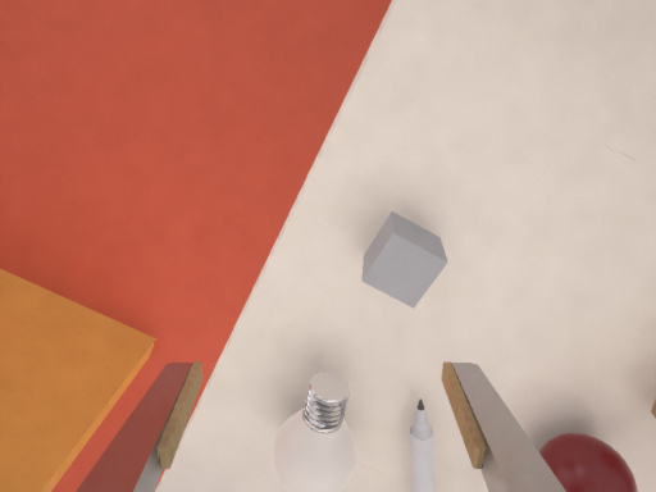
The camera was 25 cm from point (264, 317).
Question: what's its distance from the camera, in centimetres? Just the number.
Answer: 25

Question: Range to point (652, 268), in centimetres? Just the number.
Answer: 21.5

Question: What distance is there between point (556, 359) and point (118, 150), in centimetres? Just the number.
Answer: 103

